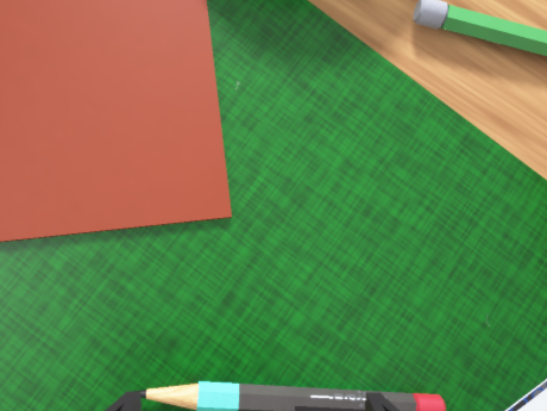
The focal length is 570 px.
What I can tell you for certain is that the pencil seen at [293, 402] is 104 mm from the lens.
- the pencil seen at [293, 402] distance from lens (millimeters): 104
